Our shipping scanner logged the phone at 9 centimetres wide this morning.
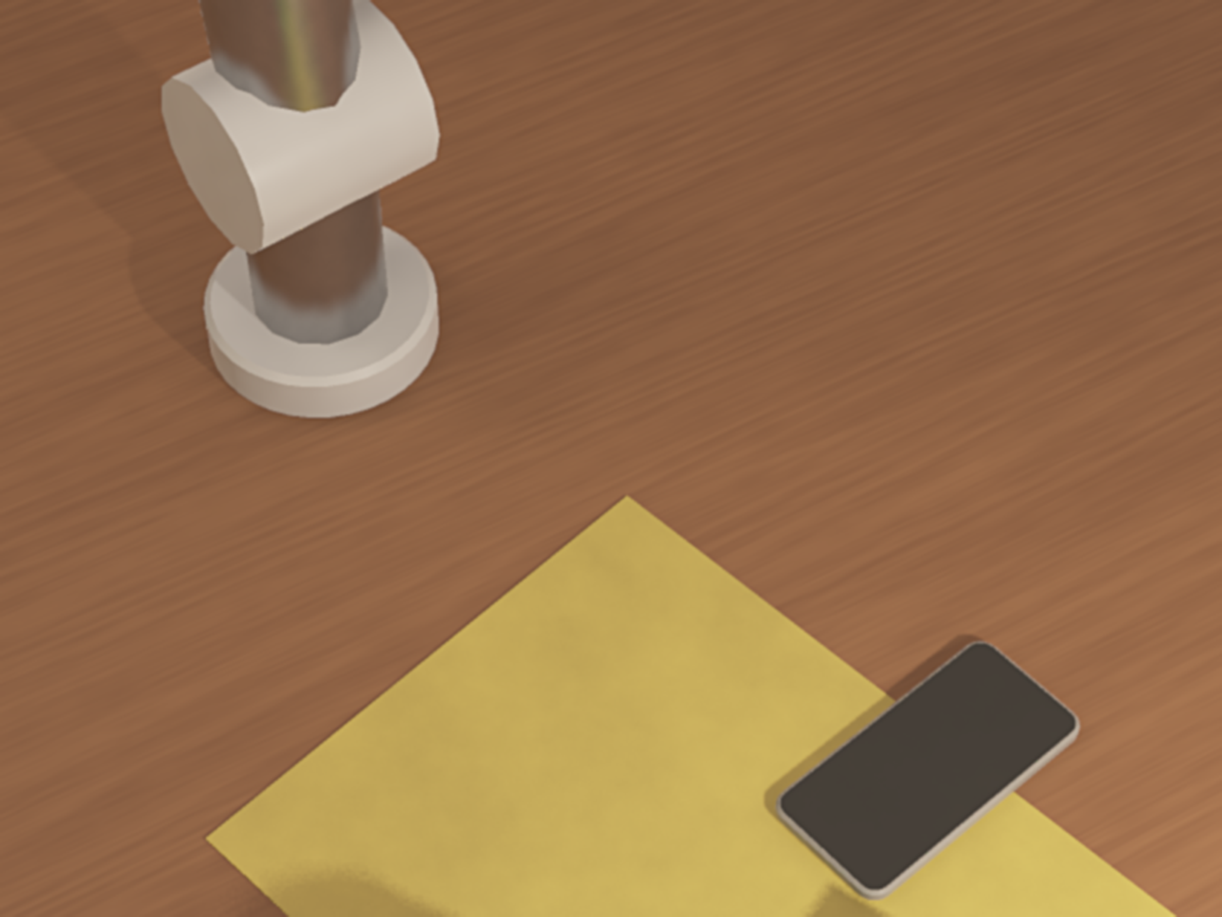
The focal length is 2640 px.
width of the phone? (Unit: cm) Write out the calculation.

Real size = 9.0 cm (given)
No estimate is needed, so the answer is 9.0 cm.
